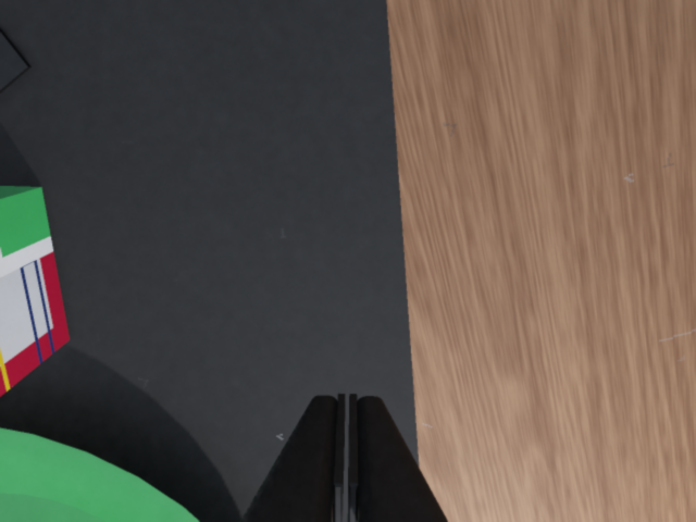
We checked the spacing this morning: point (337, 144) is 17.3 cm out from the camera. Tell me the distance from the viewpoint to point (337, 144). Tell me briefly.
Along the camera's viewing axis, point (337, 144) is 17.3 cm out.
